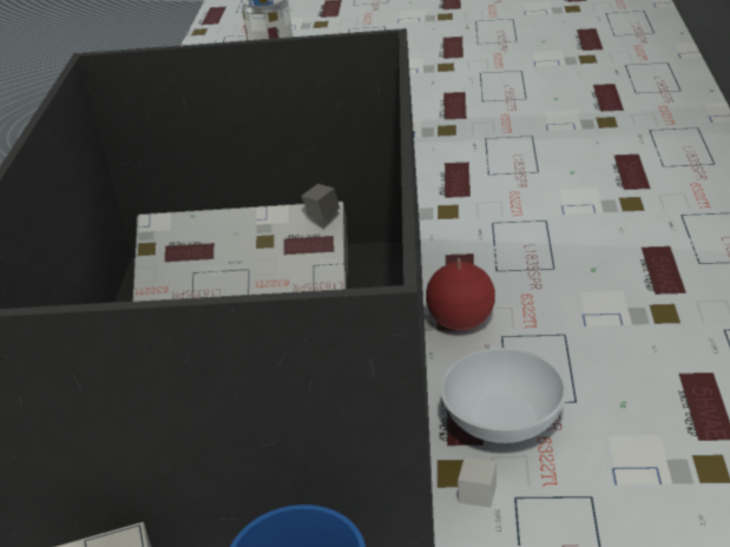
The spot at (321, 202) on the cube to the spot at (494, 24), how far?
Approx. 27.5 inches

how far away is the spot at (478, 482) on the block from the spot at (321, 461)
Approx. 5.1 inches

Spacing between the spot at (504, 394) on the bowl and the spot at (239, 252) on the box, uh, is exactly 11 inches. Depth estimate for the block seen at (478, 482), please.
Approx. 29.4 inches

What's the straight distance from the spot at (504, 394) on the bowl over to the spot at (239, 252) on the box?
11 inches

